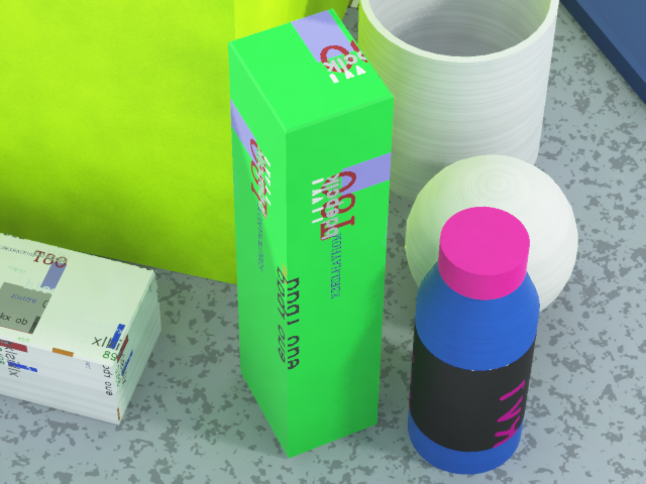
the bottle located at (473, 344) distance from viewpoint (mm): 678
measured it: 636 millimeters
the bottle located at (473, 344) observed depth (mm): 636
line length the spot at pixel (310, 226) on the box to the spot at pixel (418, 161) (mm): 157
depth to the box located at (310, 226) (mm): 604
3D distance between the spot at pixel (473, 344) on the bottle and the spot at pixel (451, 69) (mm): 121
